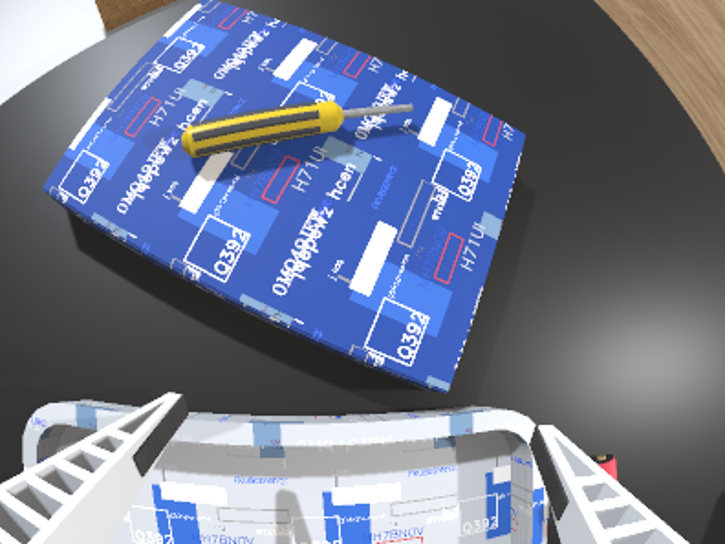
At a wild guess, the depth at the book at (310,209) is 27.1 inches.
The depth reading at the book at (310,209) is 5.5 inches.
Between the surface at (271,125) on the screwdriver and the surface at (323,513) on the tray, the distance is 5.9 inches.
